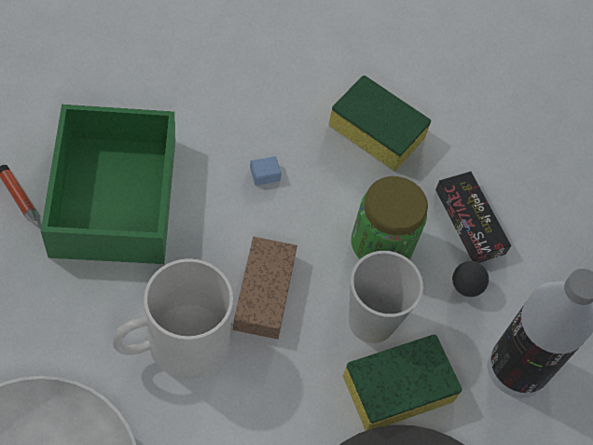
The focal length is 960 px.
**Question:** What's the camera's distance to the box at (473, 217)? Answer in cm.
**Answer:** 109.8

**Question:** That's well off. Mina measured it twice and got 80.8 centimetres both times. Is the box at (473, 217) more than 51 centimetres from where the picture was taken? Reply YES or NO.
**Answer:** YES.

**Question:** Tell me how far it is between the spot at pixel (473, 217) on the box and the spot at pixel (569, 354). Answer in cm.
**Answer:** 16.9

